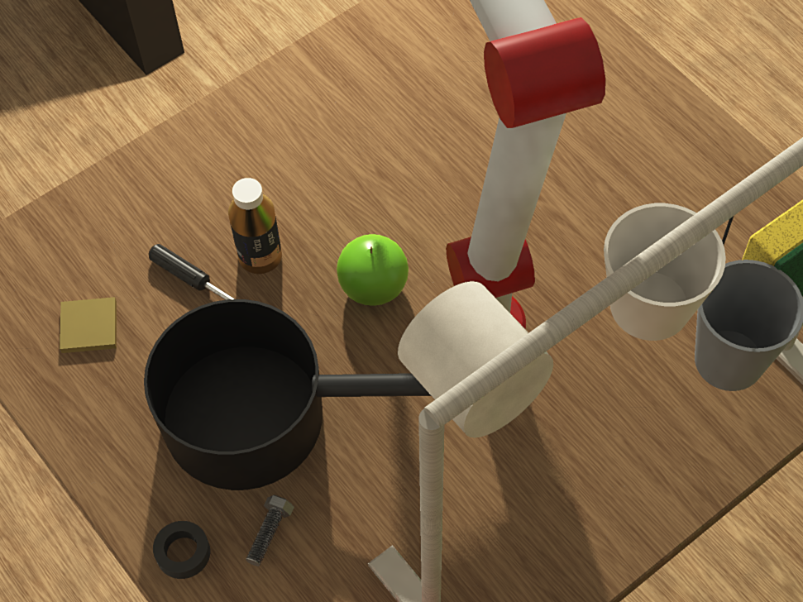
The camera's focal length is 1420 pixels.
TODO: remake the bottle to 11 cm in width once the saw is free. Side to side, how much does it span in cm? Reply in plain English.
Just about 4.6 cm.
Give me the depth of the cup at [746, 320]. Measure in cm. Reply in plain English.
Depth: 120.7 cm.
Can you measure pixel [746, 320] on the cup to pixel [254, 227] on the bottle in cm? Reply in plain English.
Around 53.4 cm, point to point.
